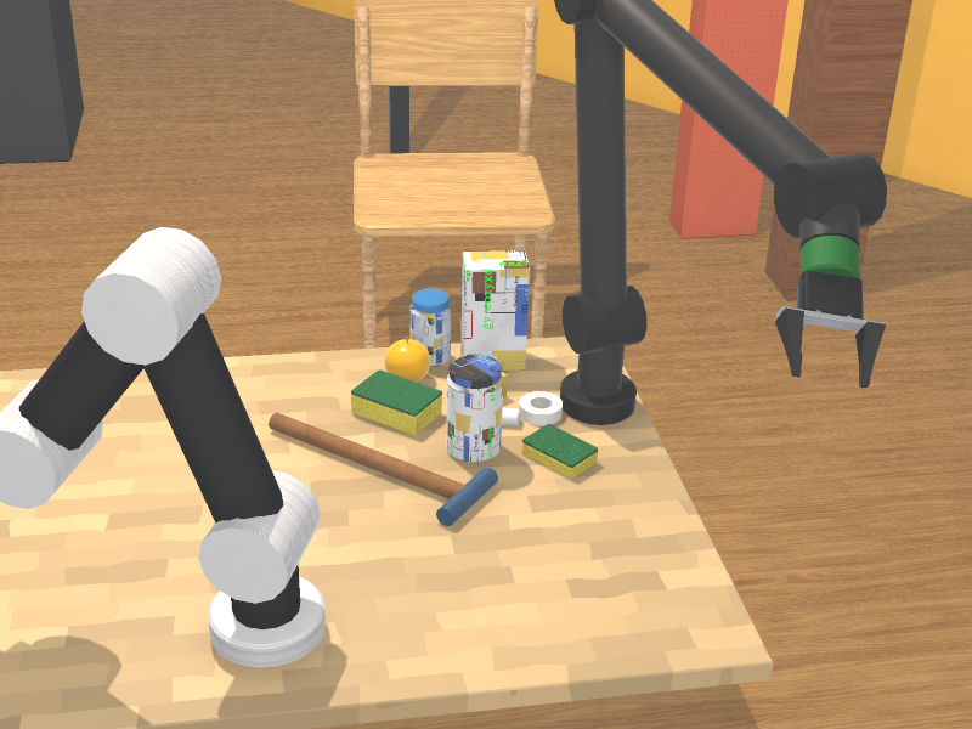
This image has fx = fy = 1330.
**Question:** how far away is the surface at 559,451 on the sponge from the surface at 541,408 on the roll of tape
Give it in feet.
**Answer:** About 0.4 feet

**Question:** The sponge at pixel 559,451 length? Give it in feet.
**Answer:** About 0.3 feet

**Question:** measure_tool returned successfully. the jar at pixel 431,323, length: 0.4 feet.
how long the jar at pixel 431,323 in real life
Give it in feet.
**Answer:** 0.4 feet

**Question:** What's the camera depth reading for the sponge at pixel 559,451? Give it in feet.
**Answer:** About 6.1 feet

